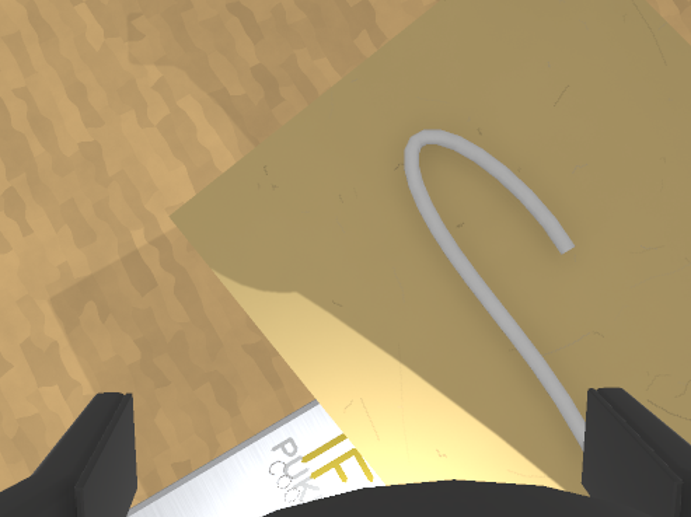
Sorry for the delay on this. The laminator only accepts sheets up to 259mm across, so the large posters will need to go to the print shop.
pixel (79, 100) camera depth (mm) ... 1014
